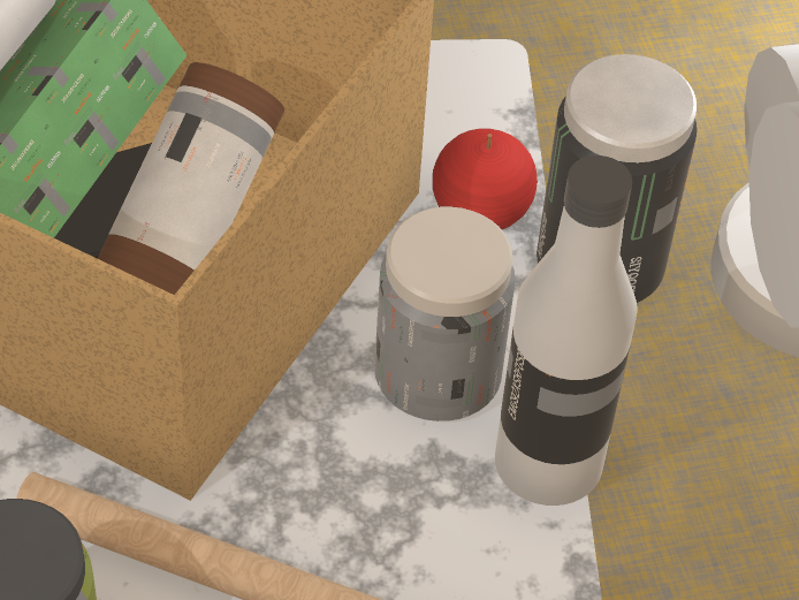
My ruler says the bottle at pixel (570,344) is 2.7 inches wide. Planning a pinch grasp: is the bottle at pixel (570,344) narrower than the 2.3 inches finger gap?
no
